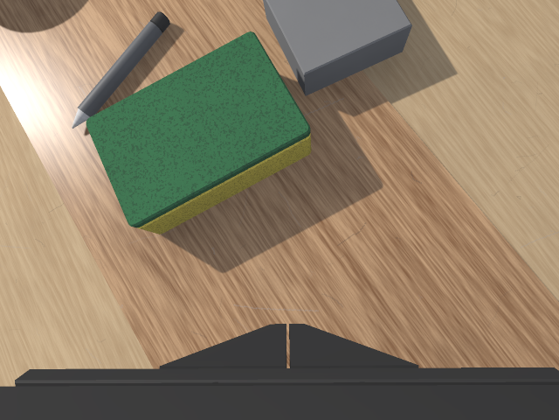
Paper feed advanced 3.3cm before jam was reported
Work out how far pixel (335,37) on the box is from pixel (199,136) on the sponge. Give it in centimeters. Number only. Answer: 9.6
